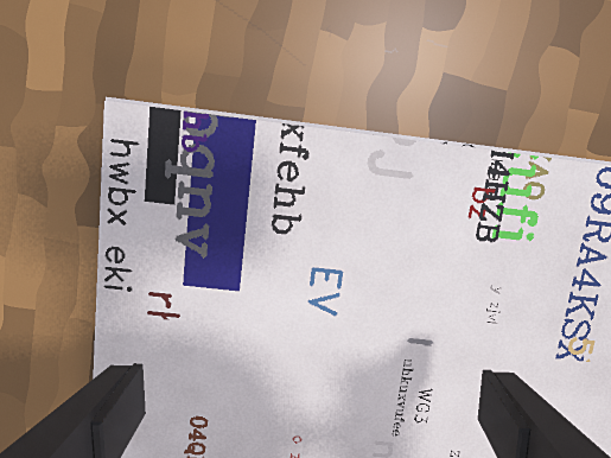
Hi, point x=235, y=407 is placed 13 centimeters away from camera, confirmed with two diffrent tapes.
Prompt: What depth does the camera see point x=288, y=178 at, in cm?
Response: 12

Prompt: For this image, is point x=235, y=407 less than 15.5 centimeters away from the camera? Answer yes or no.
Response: yes

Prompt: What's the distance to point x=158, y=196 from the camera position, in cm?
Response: 12.1

